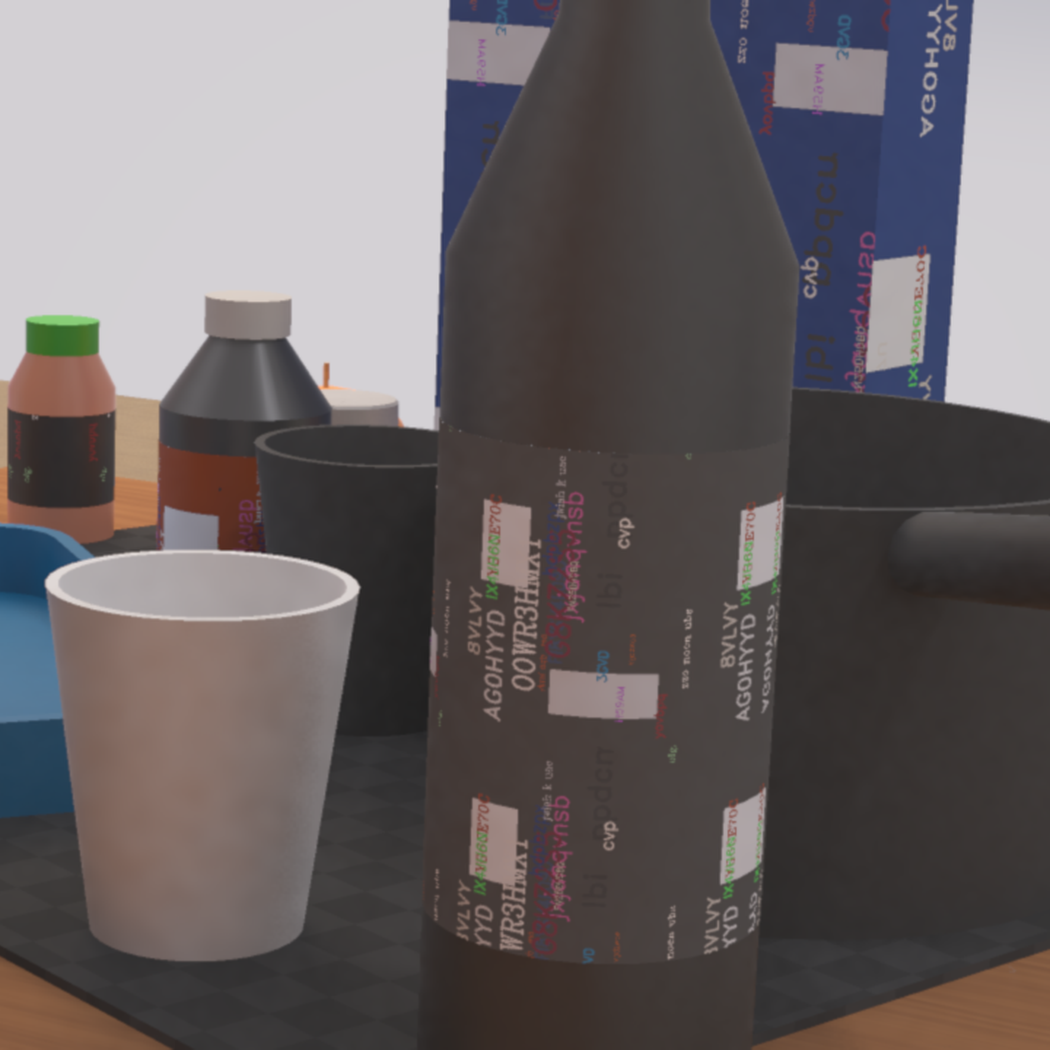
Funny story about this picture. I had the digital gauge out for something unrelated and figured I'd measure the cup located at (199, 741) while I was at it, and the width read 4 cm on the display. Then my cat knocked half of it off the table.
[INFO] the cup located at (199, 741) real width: 4 cm.
